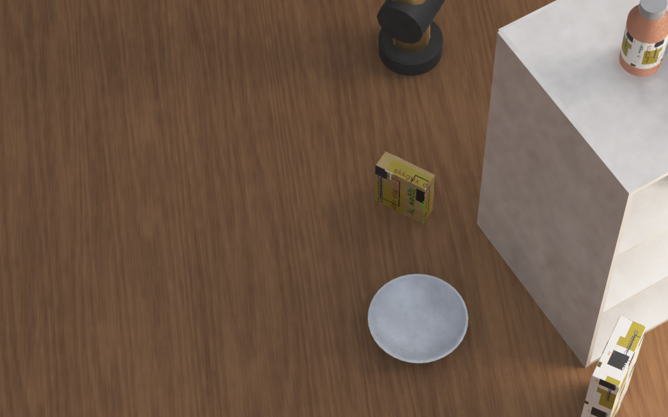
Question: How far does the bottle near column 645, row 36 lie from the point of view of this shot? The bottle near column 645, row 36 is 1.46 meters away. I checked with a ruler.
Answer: 1.46 meters

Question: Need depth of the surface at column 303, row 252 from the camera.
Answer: 1.82 meters

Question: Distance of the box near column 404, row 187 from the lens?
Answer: 1.79 meters

